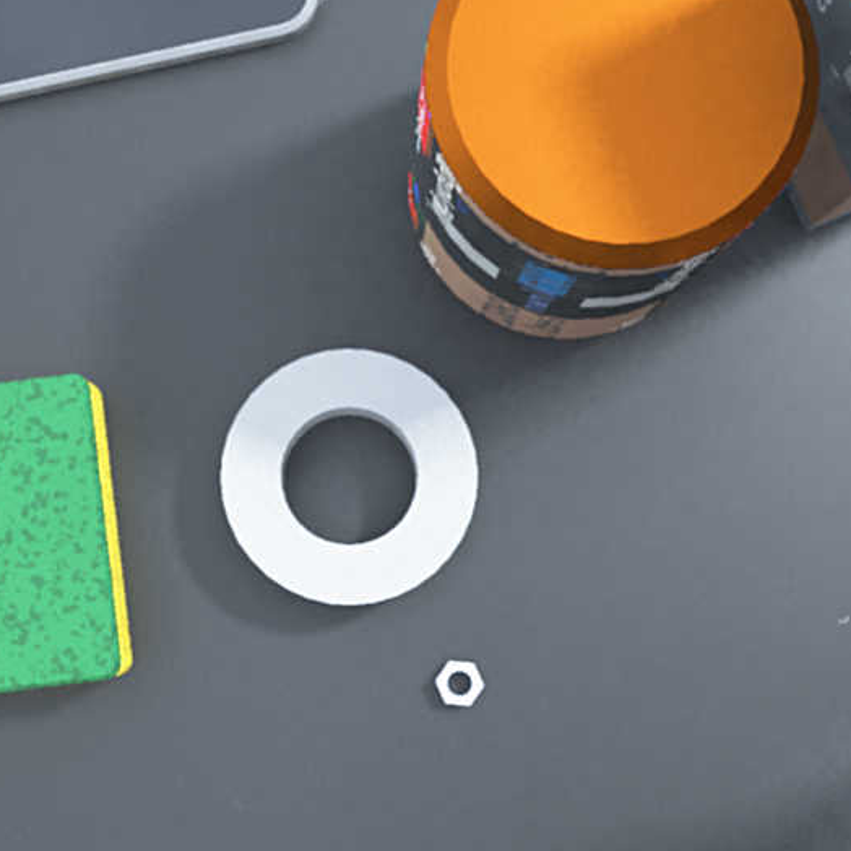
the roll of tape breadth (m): 0.058
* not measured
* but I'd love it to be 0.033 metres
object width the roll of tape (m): 0.058
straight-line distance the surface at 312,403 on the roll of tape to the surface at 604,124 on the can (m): 0.115
